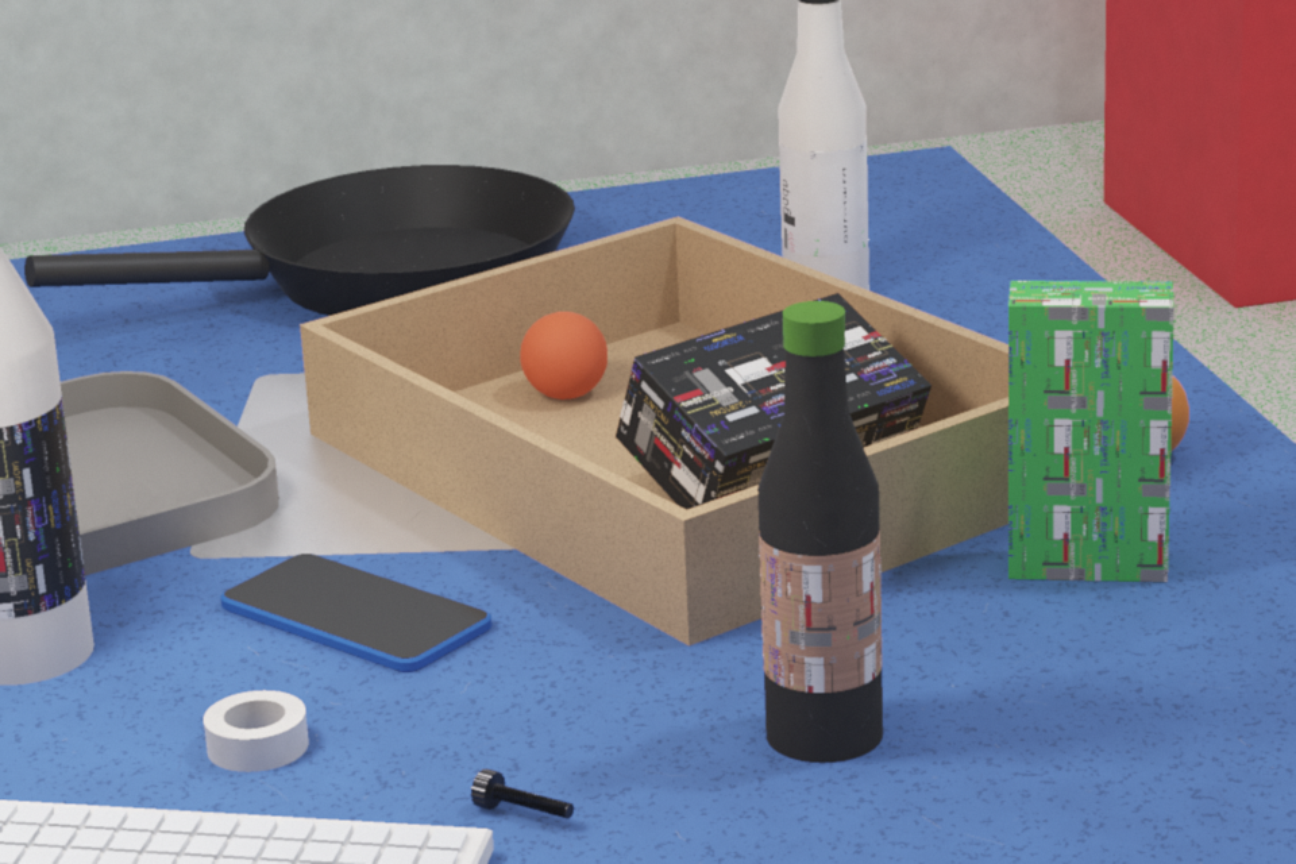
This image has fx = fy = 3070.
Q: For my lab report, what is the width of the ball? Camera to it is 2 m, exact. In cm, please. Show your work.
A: Distance from the camera: about 200.0 cm (your figure)
Edges: (520, 355), (606, 355)
Apparent size = 606 - 520 = 86 px
Real size = distance from the camera * apparent size / focal length = 200.0 * 86 / 3070 = 5.6 cm
